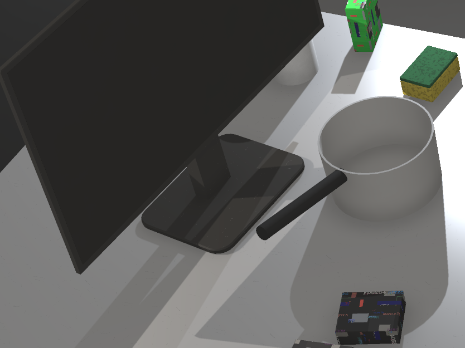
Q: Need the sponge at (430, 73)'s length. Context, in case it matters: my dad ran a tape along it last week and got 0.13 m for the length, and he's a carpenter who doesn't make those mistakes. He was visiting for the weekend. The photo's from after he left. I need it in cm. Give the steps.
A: Real size ≈ 13.0 cm (from the question)
So the length is 13.0 cm.
